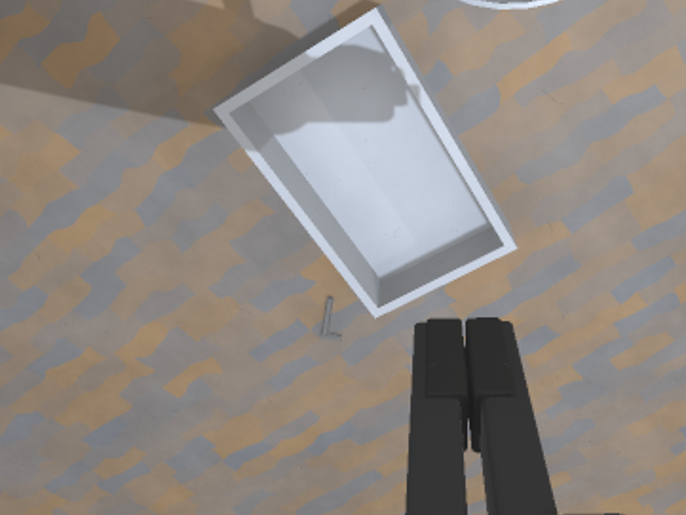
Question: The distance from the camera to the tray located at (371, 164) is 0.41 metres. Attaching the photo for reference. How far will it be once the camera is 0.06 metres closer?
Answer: That comes to 0.35 metres.

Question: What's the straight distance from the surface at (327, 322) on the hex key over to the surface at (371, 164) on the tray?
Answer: Measured point to point, the surface at (327, 322) on the hex key and the surface at (371, 164) on the tray are 0.17 metres apart.

